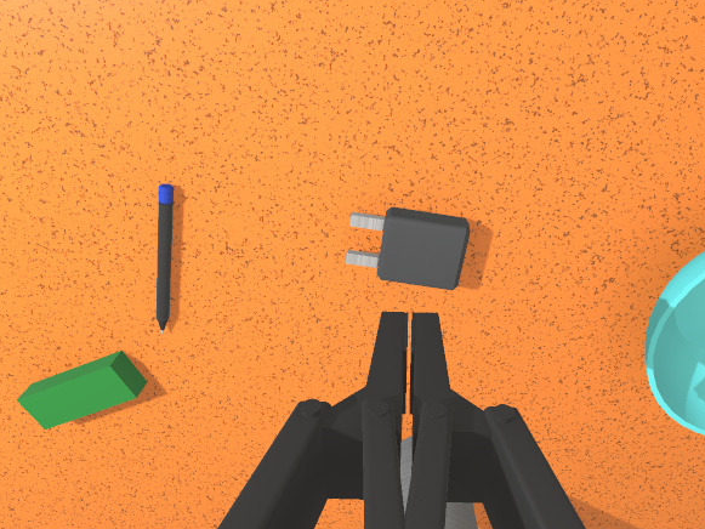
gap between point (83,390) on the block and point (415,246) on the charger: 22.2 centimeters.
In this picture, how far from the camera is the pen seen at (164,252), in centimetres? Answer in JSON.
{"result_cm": 31.2}
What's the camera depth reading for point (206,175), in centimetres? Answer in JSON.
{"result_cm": 29.5}
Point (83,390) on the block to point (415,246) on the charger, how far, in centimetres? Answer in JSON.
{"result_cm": 22.2}
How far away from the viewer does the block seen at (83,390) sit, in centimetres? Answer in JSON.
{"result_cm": 35.5}
